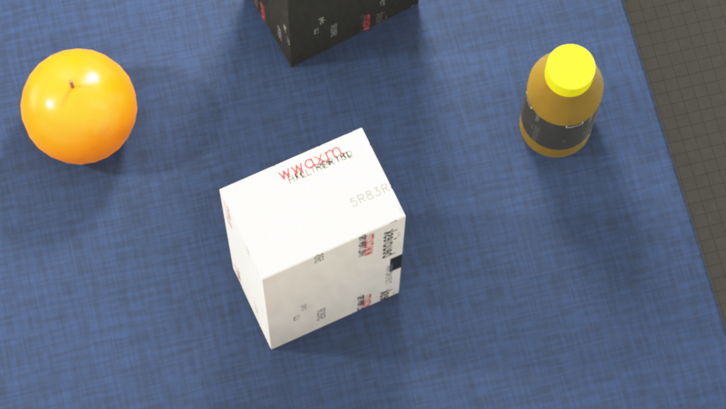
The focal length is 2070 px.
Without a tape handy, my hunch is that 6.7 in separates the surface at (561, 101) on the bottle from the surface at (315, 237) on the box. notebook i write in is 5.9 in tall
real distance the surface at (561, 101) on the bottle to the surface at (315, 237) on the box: 8.1 in
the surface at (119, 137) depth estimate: 52.2 in
